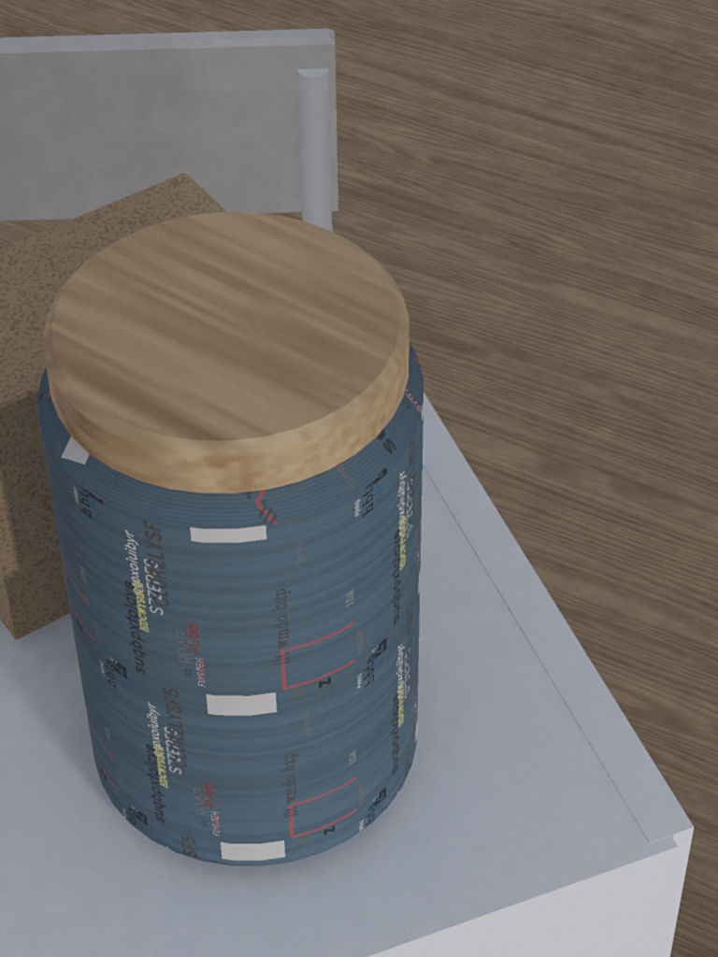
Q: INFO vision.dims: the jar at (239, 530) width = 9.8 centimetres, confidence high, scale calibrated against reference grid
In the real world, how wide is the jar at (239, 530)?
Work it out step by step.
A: Real size ≈ 9.8 cm, as given
There's nothing to calculate: the width is 9.8 cm.
